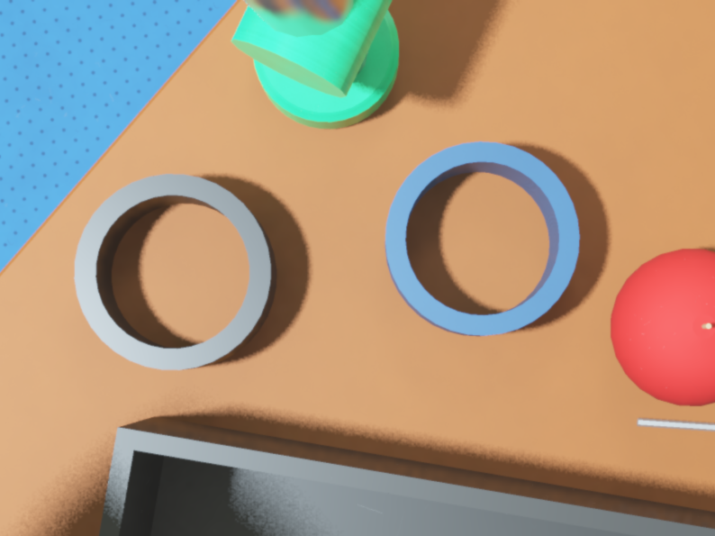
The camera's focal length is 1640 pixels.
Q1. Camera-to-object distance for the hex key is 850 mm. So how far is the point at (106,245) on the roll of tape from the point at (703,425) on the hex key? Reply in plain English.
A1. Straight-line distance, the point at (106,245) on the roll of tape to the point at (703,425) on the hex key: 320 mm.

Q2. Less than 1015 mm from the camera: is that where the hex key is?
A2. yes

